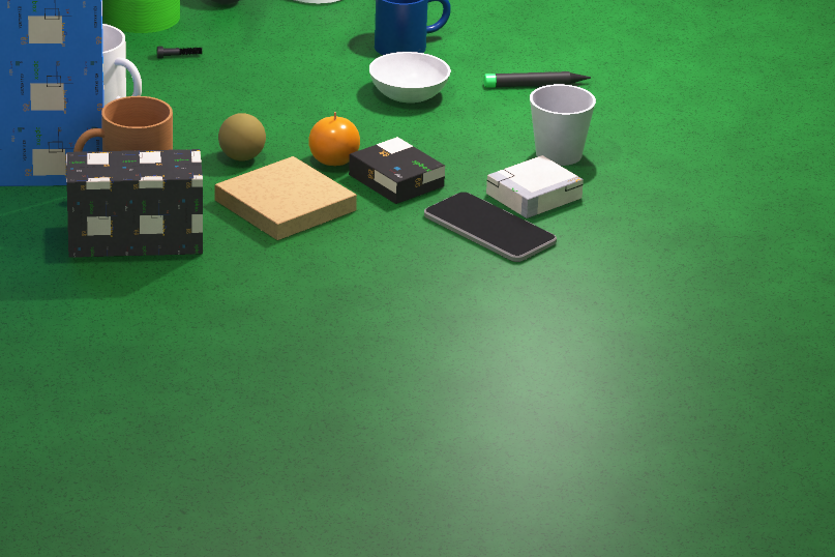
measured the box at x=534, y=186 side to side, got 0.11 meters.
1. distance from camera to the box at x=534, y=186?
Roughly 3.85 meters.
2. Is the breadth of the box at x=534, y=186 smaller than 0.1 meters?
No.
